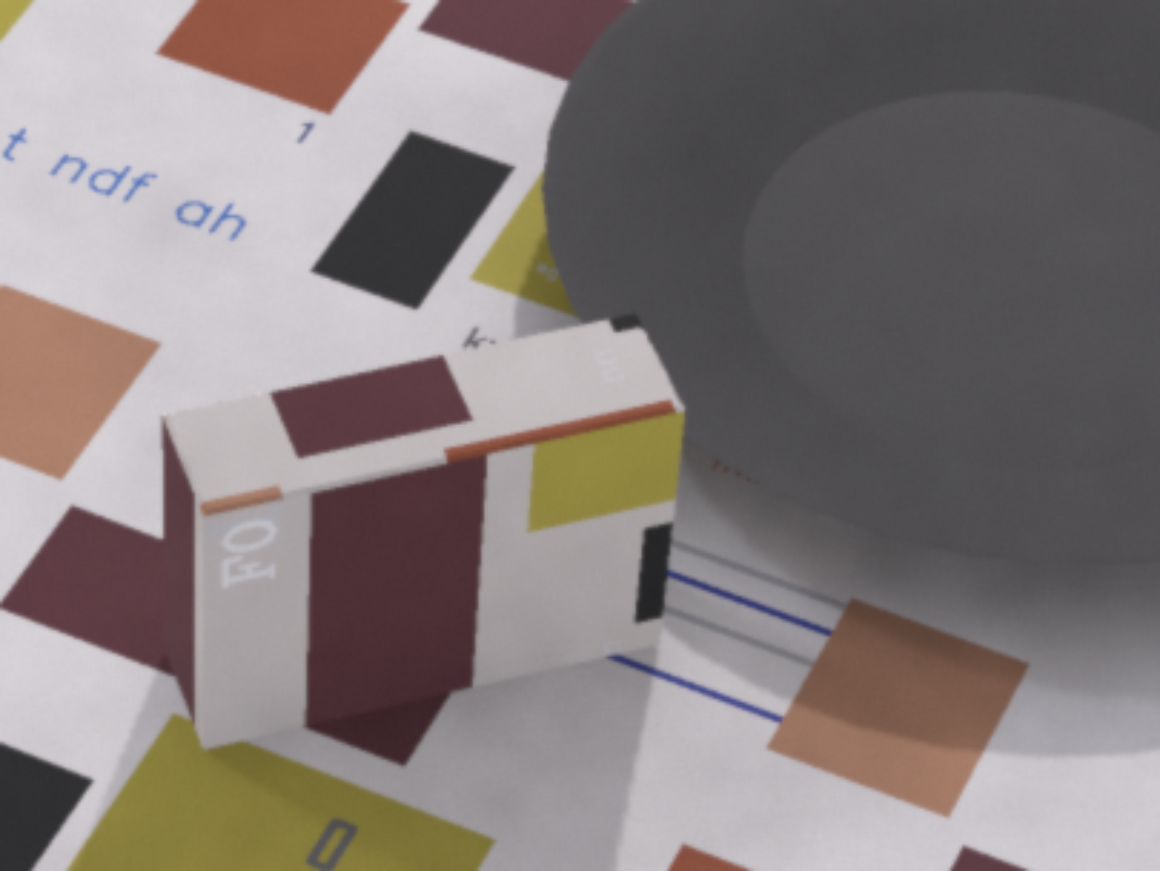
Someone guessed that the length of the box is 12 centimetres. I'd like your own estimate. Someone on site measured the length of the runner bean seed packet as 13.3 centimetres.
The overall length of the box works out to 9.3 centimetres.
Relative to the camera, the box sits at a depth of 84.1 centimetres.
